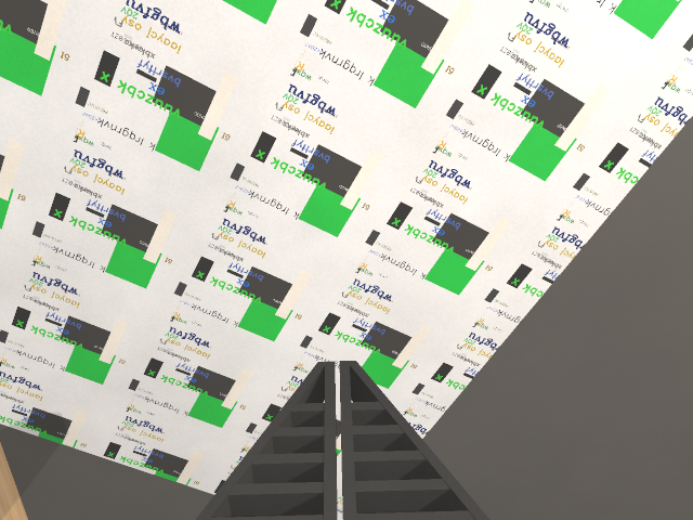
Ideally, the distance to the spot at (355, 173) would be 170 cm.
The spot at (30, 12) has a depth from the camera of 17.1 cm.
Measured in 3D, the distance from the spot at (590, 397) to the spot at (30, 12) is 24.7 cm.
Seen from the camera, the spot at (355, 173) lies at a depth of 19.8 cm.
